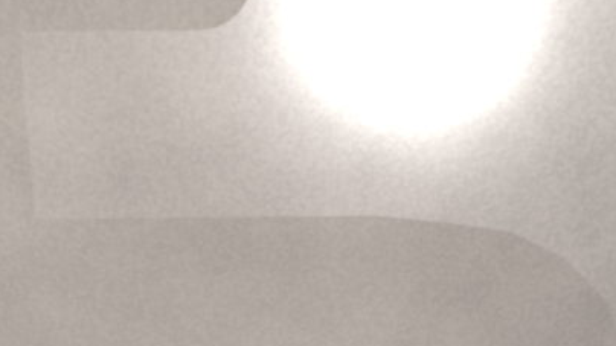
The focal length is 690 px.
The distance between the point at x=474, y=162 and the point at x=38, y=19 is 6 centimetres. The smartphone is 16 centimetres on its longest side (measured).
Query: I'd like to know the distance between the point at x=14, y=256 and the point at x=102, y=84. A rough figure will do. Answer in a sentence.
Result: It comes to 3 centimetres.
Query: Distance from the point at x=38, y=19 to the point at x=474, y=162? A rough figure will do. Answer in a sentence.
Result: It comes to 6 centimetres.
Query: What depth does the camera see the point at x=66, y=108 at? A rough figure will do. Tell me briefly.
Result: 9 centimetres from the camera.
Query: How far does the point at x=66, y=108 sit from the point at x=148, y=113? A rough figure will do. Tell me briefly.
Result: 1 centimetre
